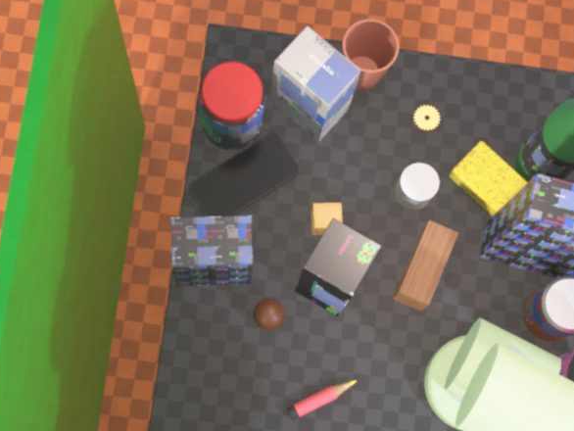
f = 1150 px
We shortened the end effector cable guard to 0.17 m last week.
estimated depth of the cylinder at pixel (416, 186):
1.57 m
